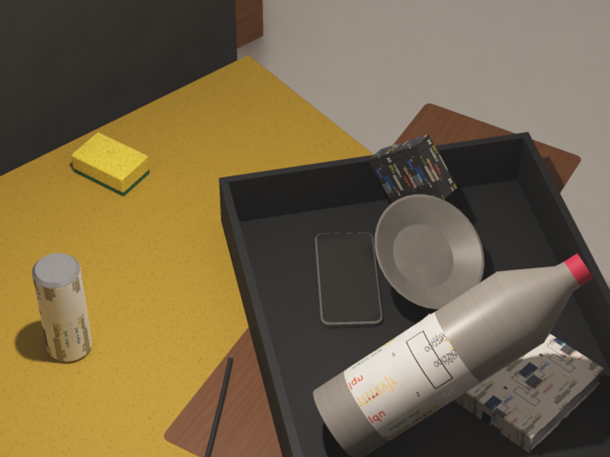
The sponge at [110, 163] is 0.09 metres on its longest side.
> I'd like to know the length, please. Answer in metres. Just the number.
0.09
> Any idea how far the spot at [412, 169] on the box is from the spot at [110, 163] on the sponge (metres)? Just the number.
0.39
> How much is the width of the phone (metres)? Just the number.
0.07
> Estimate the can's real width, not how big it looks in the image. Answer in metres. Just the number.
0.05
